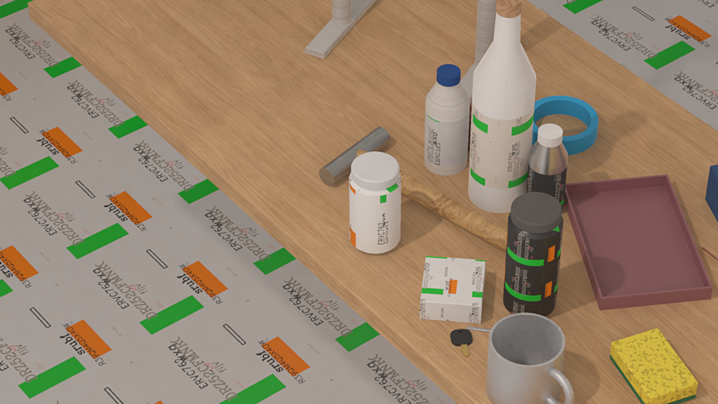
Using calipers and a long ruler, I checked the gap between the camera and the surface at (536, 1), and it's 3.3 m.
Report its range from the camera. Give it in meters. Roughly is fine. 3.3
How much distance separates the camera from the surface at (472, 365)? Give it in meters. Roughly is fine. 1.8
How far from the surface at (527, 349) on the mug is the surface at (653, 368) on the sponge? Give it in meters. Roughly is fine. 0.1
